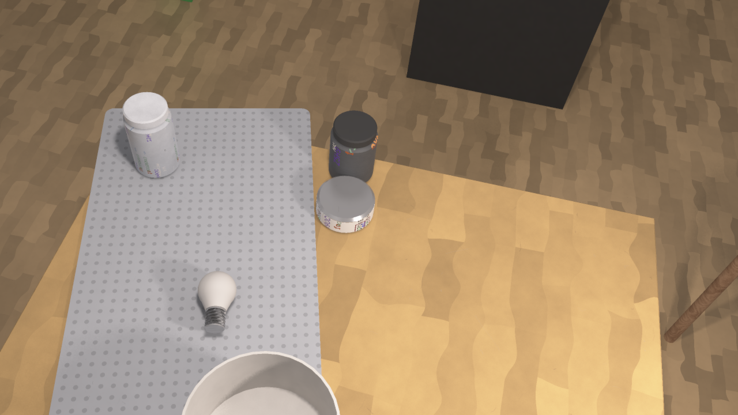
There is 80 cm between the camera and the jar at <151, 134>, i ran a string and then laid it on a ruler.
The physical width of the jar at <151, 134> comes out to 5.2 cm.
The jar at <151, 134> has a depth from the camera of 80 cm.
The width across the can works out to 6.7 cm.
